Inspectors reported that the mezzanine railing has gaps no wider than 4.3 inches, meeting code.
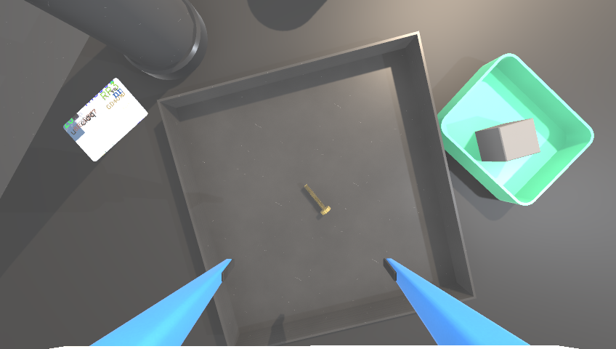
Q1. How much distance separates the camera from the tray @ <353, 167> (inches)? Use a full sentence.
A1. The camera sees the tray @ <353, 167> at a depth of 10.6 inches.

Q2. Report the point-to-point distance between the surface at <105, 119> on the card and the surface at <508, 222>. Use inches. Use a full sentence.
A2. The surface at <105, 119> on the card and the surface at <508, 222> are 18.9 inches apart.

